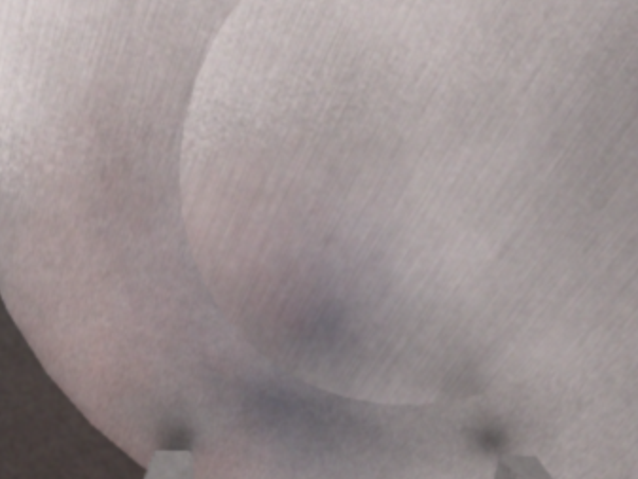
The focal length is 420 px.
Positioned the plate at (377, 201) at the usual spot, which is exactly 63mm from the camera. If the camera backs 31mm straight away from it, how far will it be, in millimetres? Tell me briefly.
That comes to 94mm.
